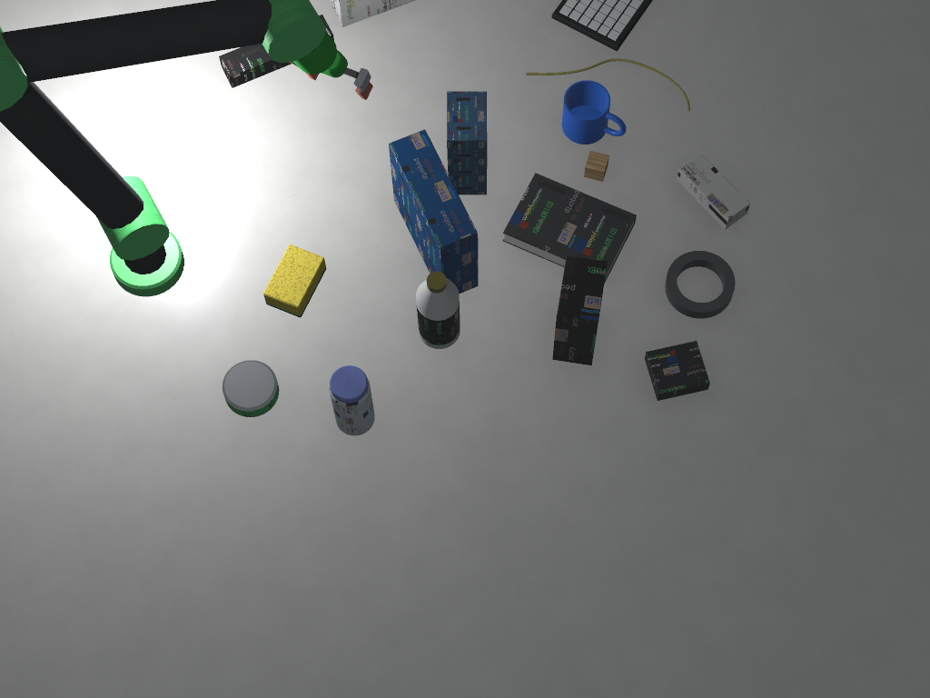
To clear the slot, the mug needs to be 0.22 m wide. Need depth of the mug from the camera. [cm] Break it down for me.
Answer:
True span ~ 9.2 cm
Opposite edges: (562, 127), (609, 103)
Span in pixels = sqrt((609 - 562)**2 + (127 - 103)**2) = 53 px
Focal length ~ 1690 px
Depth = focal length * true span / span in pixels = 1690 * 9.2 / 53 = 293.4 cm
